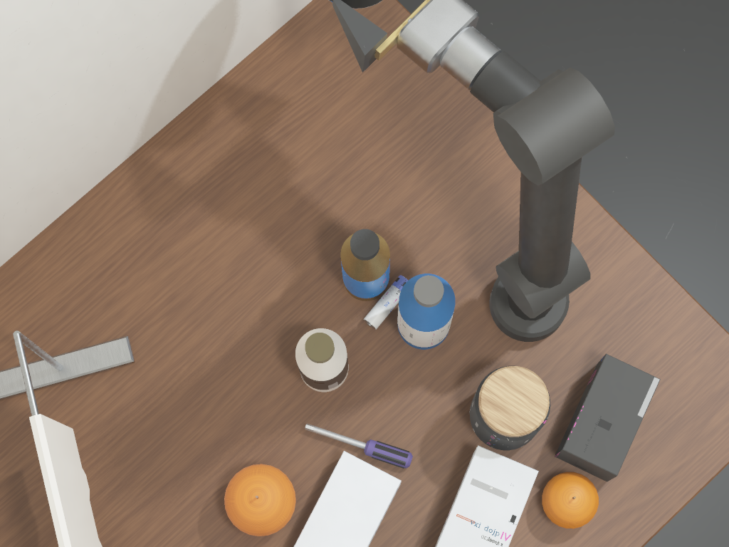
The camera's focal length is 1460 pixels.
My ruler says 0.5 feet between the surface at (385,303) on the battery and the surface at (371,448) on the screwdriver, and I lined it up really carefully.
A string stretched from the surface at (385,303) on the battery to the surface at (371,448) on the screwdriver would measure 0.5 feet.
